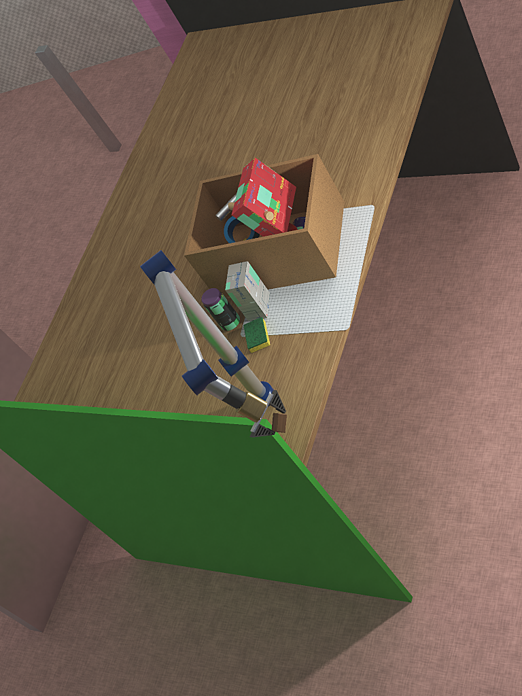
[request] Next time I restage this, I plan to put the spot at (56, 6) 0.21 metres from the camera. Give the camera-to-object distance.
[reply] 5.89 metres.
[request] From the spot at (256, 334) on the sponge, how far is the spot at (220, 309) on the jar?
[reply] 0.13 metres.
